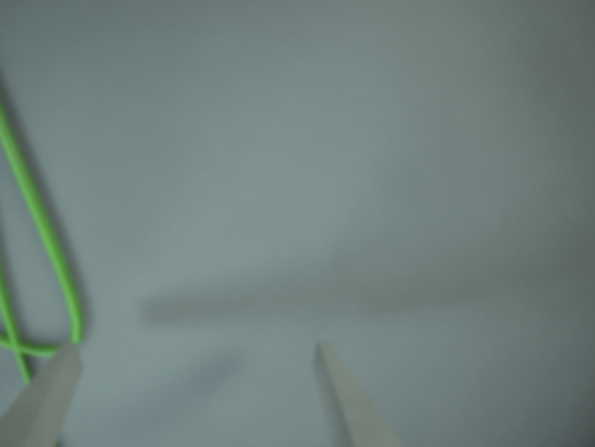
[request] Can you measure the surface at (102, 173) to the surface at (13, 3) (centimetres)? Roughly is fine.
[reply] Straight line: 8 centimeters.
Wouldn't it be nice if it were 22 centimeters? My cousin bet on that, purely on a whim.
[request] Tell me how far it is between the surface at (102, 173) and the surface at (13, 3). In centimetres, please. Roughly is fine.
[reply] 8 centimeters
